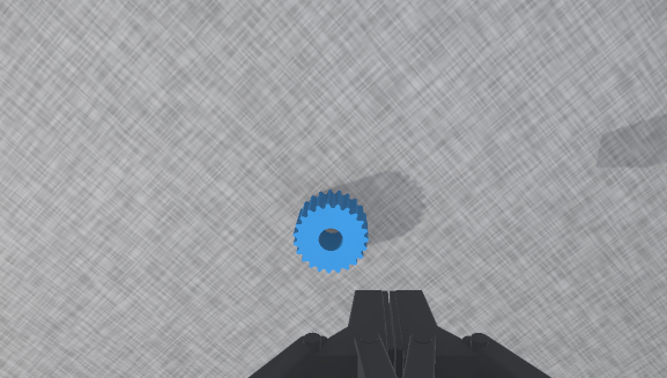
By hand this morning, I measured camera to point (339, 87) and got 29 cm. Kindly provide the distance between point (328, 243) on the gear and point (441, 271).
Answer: 8.1 cm
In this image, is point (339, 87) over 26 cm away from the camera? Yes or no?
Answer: Yes
